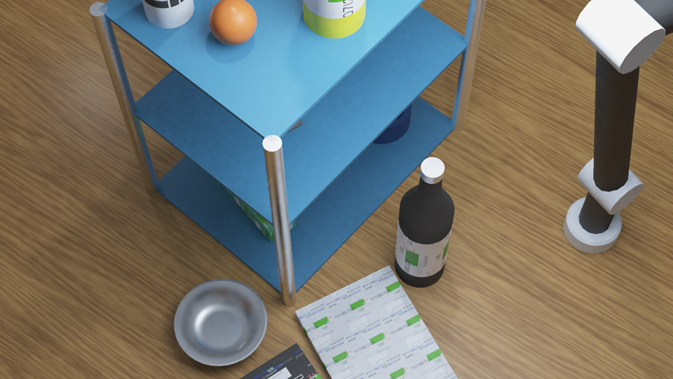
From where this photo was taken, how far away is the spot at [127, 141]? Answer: approx. 6.1 feet
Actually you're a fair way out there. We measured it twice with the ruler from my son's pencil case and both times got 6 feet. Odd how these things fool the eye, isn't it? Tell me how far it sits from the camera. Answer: 6 feet
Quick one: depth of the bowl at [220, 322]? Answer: approx. 5.5 feet
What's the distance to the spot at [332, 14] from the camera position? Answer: approx. 4.4 feet
